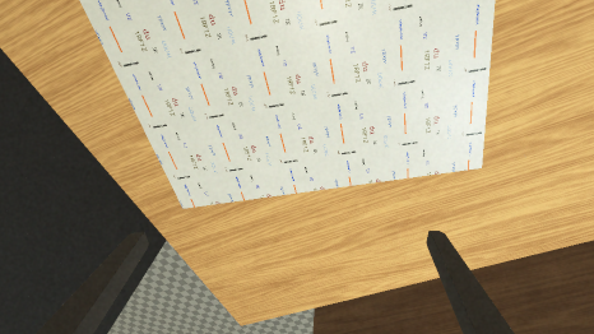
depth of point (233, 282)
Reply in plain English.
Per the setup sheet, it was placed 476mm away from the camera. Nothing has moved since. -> The depth is 476mm.
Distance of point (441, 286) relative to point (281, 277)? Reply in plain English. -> I get 474mm.
